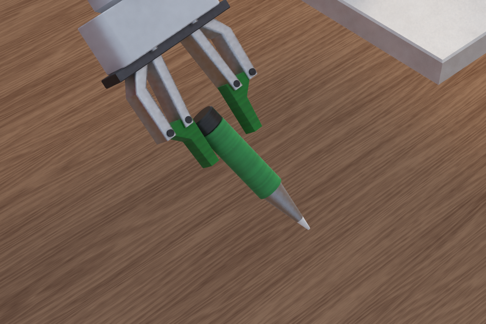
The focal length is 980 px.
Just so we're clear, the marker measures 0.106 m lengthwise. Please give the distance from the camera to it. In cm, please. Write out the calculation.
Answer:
True size = 10.6 cm (from the question)
Edges: (198, 113), (308, 229)
Size in pixels = sqrt((308 - 198)**2 + (229 - 113)**2) = 160 px
Depth = focal length * true size / size in pixels = 980 * 10.6 / 160 = 64.9 cm
